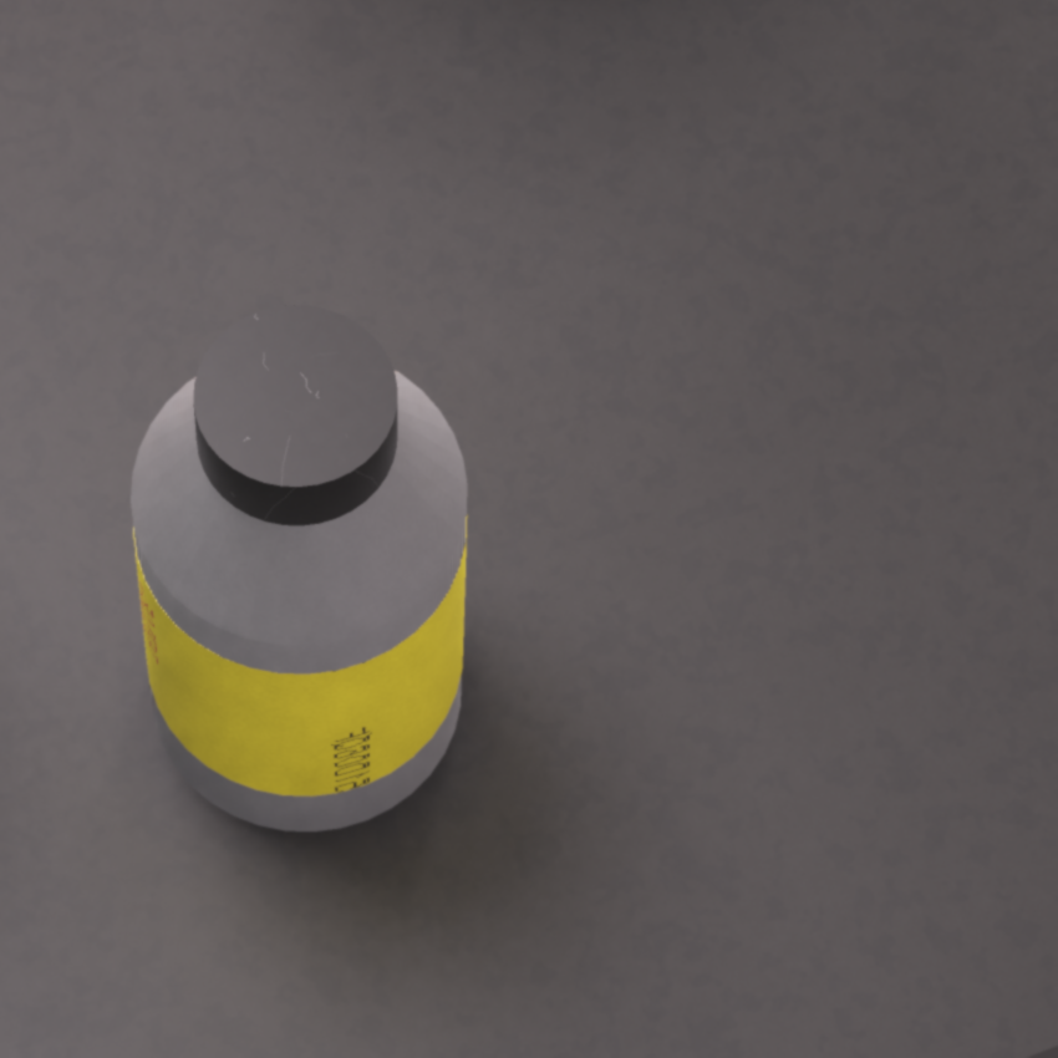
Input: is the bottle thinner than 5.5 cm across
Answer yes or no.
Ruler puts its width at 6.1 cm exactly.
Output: no
